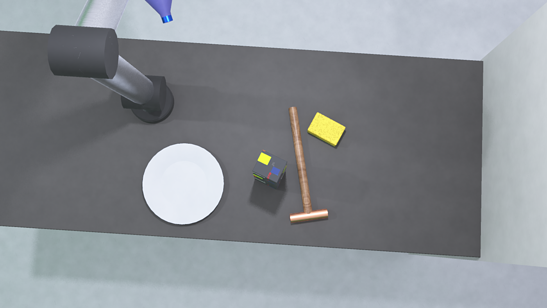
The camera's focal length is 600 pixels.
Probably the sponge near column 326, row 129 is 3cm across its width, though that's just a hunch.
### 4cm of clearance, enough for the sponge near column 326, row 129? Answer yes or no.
no

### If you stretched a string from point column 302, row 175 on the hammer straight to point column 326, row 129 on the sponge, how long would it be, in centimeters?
15

